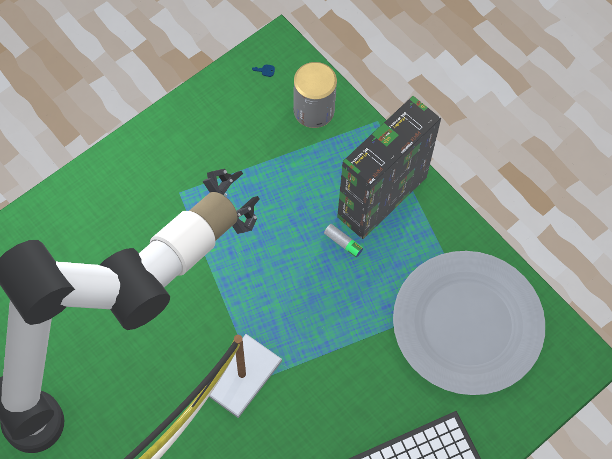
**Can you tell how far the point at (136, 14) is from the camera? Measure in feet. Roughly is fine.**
11 feet

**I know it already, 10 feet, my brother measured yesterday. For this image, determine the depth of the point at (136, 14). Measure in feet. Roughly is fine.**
10 feet

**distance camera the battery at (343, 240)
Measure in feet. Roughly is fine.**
6 feet

